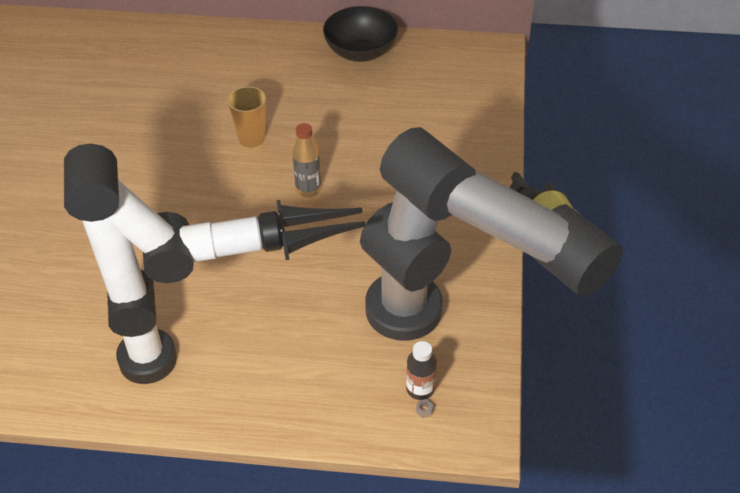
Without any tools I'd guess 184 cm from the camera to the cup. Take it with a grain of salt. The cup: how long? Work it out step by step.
Distance from the camera ≈ 210.7 cm
Edges: (246, 86), (246, 146)
Apparent size = 146 - 86 = 60 px
Focal length ≈ 1040 px
Actual size = distance from the camera · apparent size / focal length = 210.7 · 60 / 1040 = 12.2 cm
